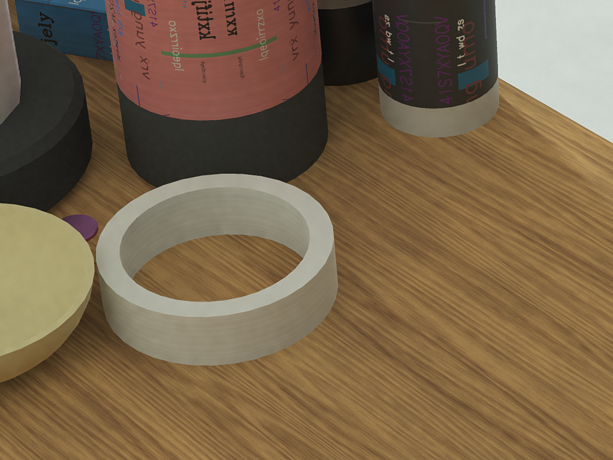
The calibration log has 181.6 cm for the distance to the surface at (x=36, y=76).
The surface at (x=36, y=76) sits 181.6 cm from the camera.
